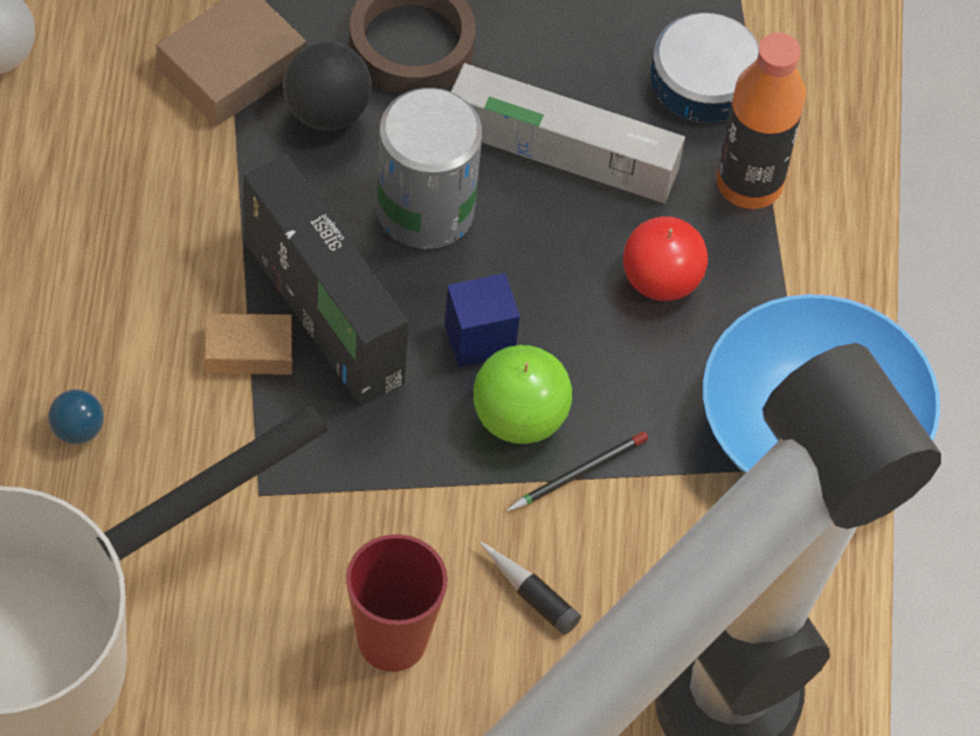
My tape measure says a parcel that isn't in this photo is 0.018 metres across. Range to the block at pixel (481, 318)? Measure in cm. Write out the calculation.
Actual size ≈ 5.6 cm
Endpoints: (445, 328), (517, 310)
Size in the image = √((517 - 445)² + (328 - 310)²) = 74 px
Focal length ≈ 3300 px
Distance = focal length × actual size / size in the image = 3300 × 5.6 / 74 = 249.7 cm
